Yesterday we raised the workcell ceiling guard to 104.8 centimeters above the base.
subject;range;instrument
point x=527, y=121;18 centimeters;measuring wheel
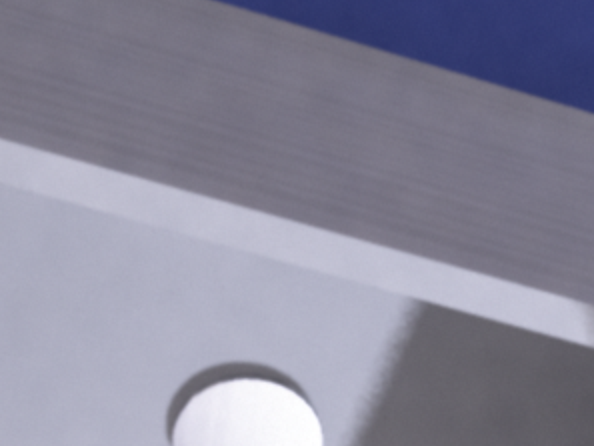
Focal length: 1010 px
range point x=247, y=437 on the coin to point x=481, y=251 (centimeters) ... 11.8
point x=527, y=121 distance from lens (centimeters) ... 18
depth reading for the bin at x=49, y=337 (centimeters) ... 21.1
